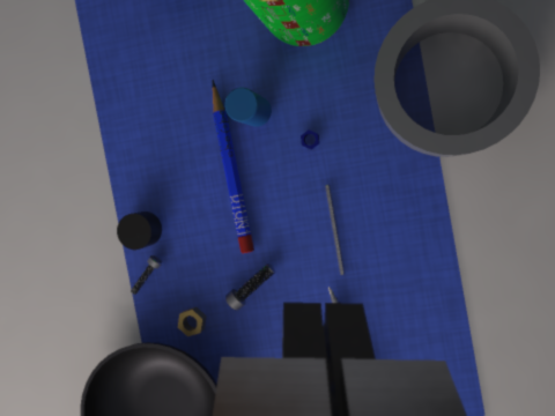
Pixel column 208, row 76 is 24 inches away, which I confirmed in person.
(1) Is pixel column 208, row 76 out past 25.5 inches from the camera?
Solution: no
